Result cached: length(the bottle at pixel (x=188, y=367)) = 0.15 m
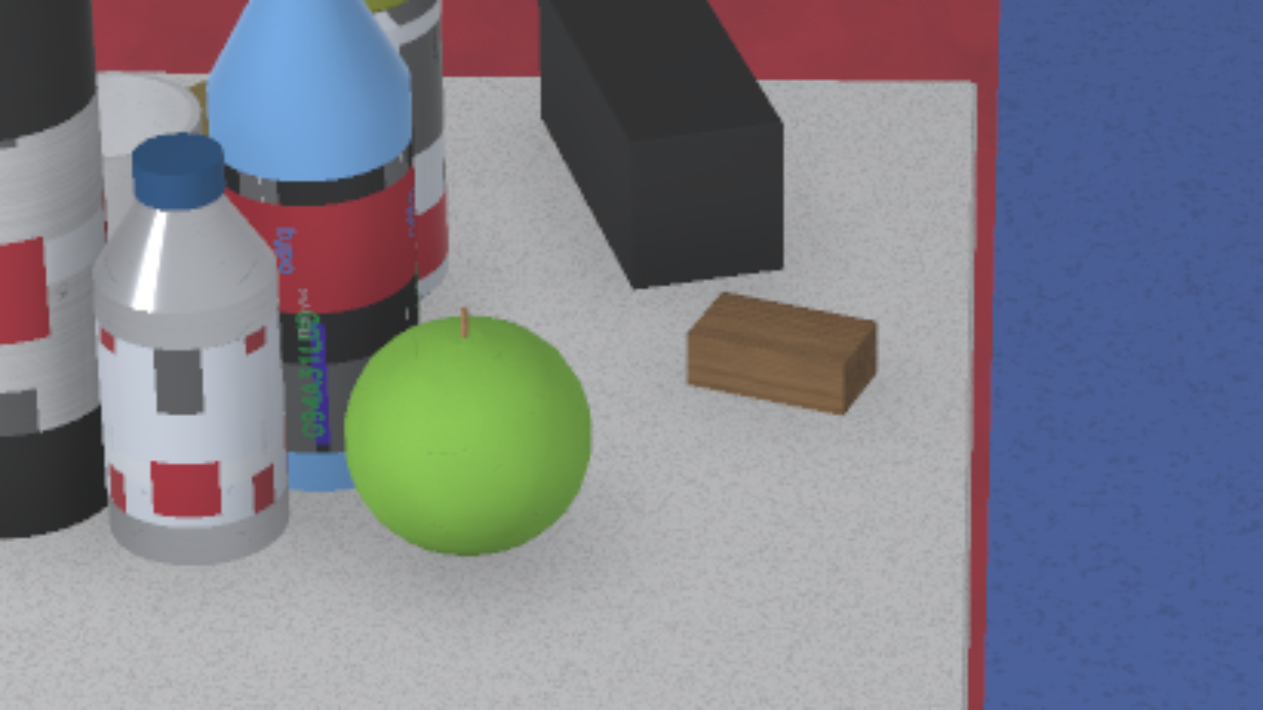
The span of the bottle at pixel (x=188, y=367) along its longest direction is 0.15 m.
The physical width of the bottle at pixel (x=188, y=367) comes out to 0.06 m.
